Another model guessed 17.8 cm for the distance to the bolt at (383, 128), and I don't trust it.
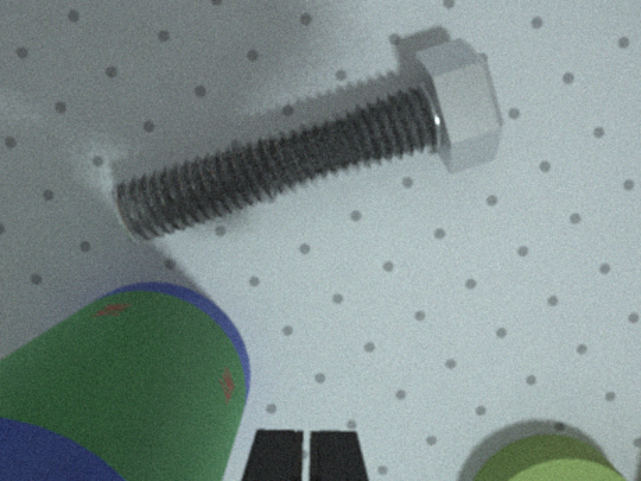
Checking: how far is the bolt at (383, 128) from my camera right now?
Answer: 18.9 cm
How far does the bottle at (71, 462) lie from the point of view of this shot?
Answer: 10.2 cm
